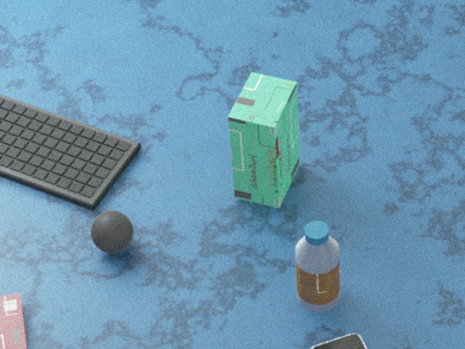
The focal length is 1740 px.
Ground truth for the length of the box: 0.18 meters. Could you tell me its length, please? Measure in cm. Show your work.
True span ≈ 18.0 cm (your figure)
Answer: 18.0 cm
